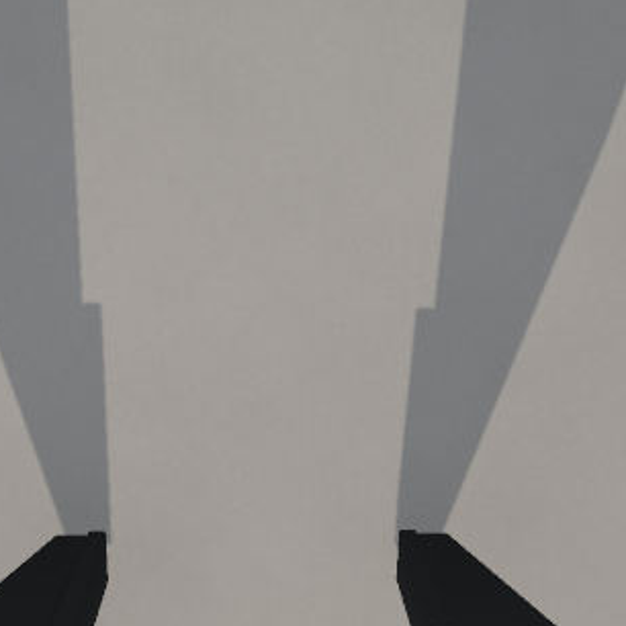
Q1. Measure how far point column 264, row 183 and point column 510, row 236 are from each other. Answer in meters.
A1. ~0.03 meters

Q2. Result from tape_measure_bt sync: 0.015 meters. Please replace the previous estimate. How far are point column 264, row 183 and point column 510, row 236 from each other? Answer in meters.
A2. 0.015 meters

